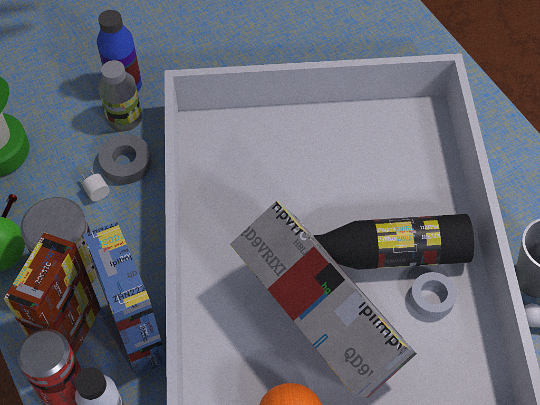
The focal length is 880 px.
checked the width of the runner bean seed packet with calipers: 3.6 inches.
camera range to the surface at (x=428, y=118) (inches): 47.8
